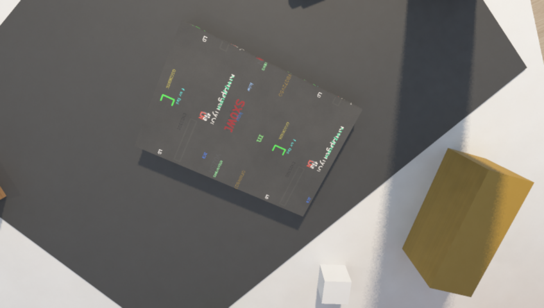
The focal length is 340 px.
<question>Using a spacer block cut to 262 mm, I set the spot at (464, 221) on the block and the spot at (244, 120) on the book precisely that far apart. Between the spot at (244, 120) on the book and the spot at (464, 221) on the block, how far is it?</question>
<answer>262 mm</answer>
